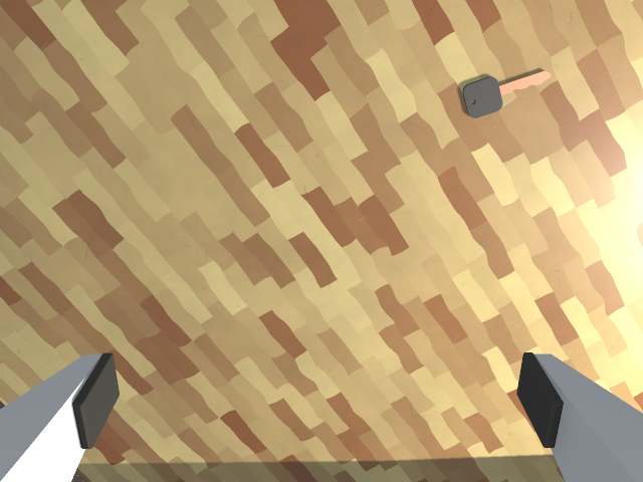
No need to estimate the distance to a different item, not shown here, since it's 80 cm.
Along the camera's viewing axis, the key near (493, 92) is 37 cm out.
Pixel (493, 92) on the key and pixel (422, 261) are 13 cm apart.
